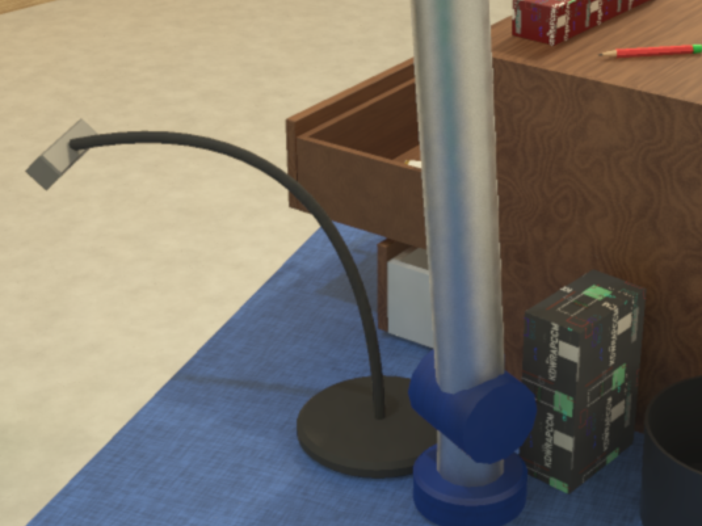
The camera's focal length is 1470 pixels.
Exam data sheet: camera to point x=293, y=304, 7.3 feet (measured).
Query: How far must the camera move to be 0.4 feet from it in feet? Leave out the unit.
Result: 6.9
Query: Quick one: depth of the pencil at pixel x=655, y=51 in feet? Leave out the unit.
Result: 5.9
